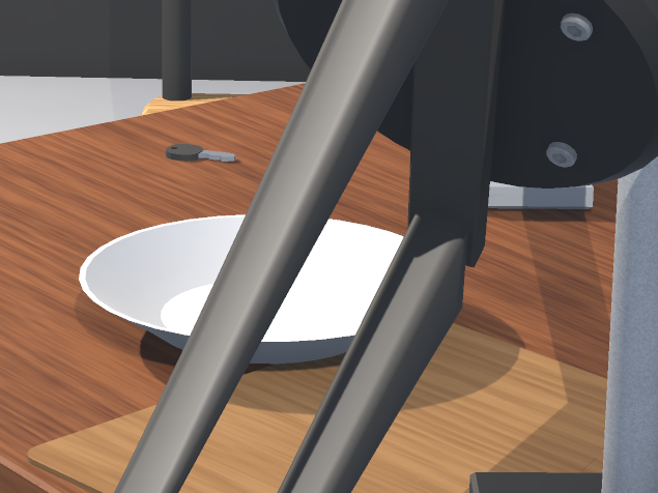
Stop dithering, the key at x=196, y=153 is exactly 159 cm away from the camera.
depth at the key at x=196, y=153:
159 cm.
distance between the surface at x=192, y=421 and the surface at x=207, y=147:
126 cm.
